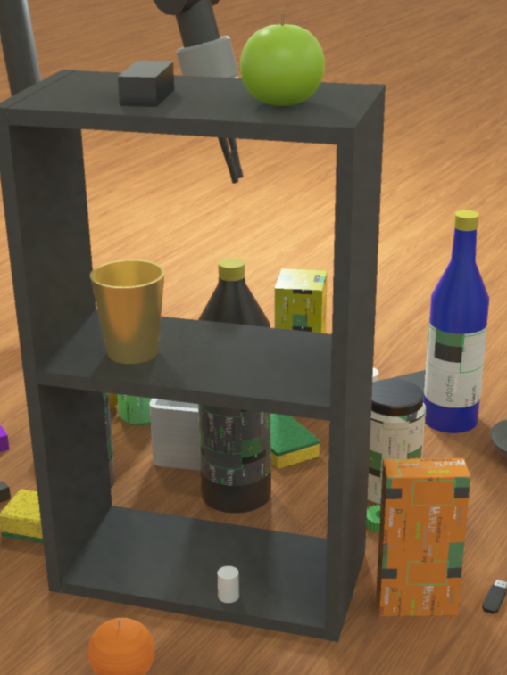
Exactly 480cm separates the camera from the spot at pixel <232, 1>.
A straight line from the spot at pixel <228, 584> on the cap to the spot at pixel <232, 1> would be 399.1cm long.
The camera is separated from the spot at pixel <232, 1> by 480cm.
